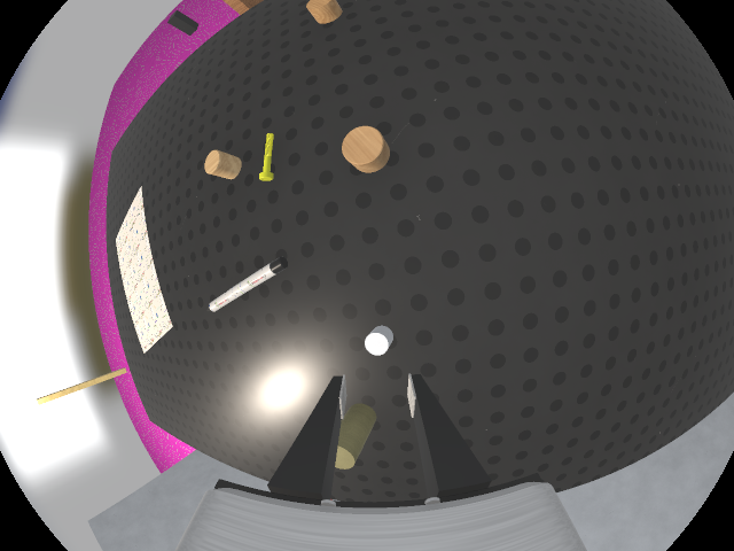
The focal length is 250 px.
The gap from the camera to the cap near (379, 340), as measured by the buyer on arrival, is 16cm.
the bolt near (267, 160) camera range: 18cm.
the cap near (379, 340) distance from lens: 16cm.
